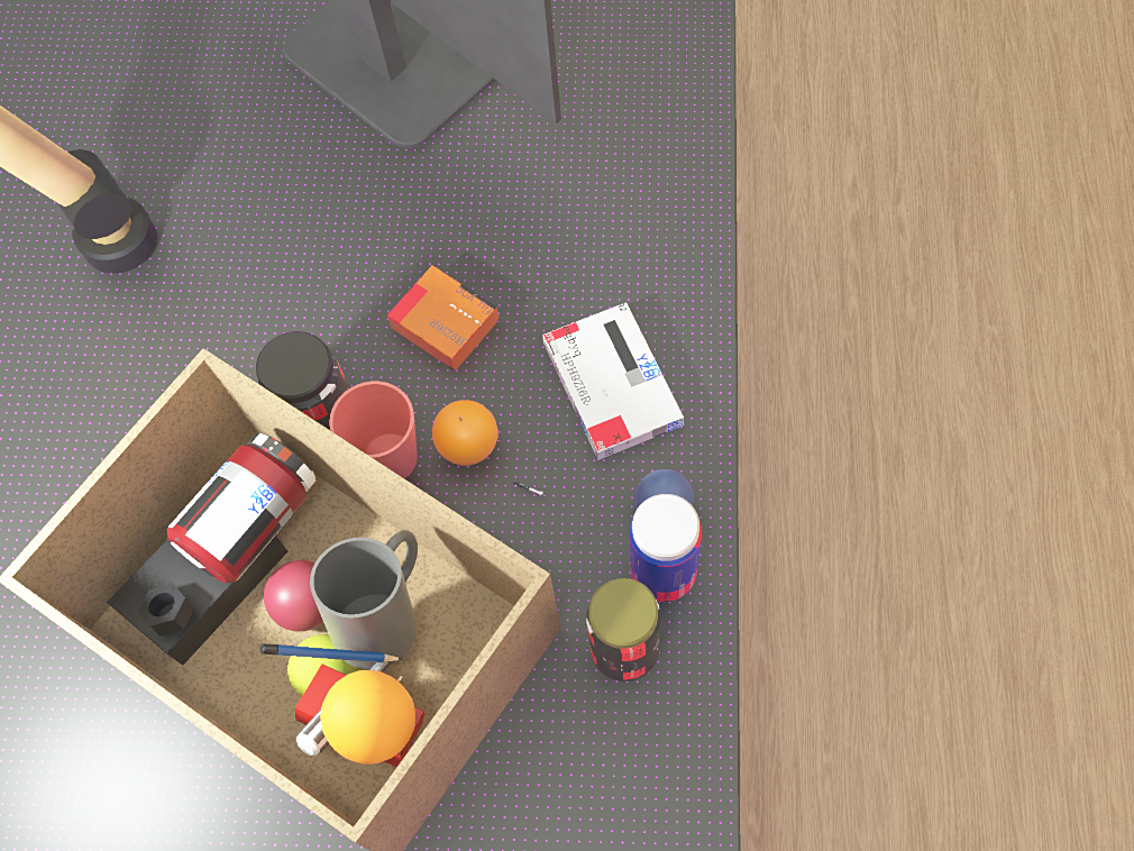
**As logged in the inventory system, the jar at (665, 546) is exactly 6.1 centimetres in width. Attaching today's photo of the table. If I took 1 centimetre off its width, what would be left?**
5.1 centimetres

